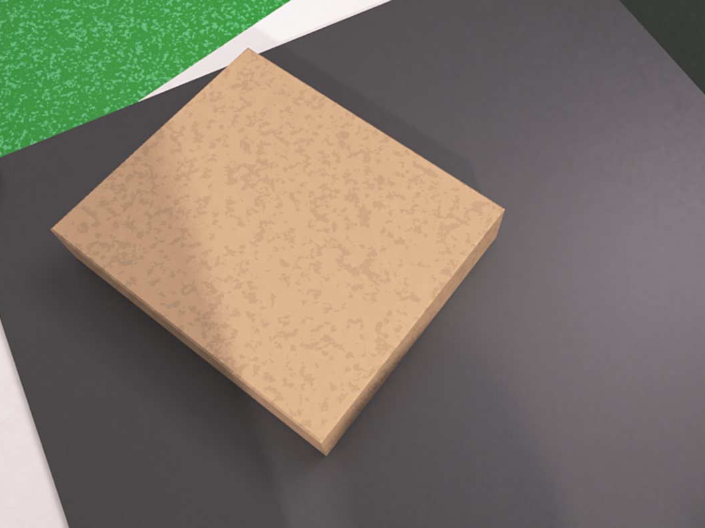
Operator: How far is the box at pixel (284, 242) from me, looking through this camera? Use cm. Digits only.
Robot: 27
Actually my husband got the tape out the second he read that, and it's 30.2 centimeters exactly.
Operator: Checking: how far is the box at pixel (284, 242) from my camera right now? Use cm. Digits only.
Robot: 30.2
